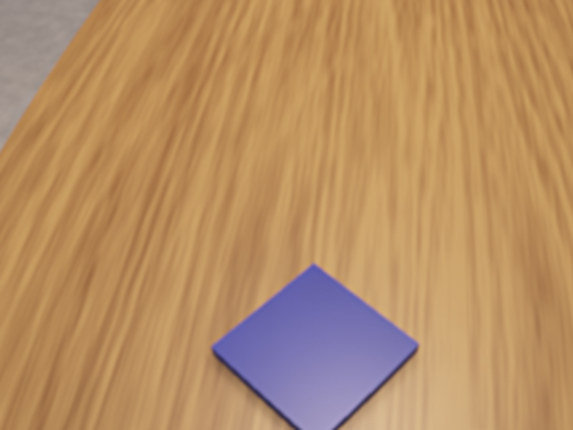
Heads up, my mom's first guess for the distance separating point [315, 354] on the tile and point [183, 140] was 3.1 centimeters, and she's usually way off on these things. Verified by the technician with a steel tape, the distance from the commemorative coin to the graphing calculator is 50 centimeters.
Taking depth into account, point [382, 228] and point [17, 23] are 228.3 centimeters apart.
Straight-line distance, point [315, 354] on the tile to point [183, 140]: 18 centimeters.
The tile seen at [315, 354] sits 29.8 centimeters from the camera.
